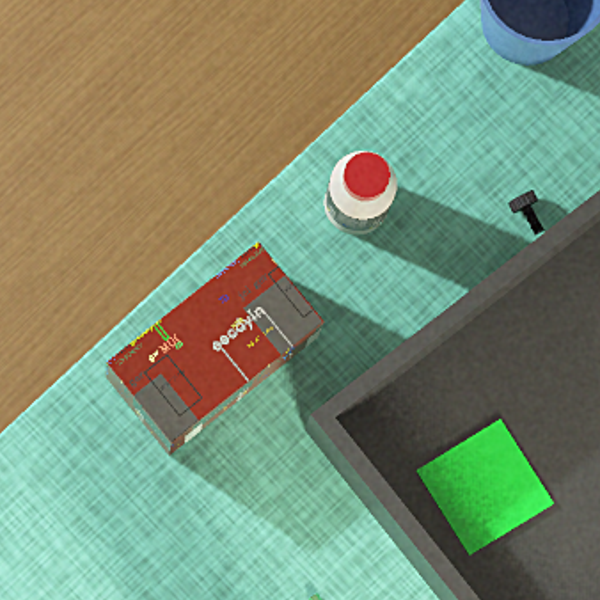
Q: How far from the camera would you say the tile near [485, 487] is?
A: 2.52 meters
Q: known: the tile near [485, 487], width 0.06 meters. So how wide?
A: 0.06 meters
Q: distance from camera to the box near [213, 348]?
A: 2.25 meters
